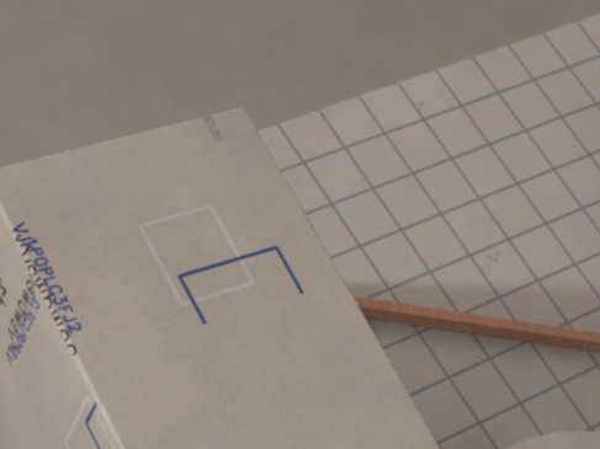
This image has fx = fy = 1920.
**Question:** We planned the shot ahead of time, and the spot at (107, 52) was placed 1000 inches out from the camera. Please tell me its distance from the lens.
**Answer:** About 66.3 inches, going by the photo. Is 1000 inches a typo?

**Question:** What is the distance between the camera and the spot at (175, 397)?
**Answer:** 15.7 inches

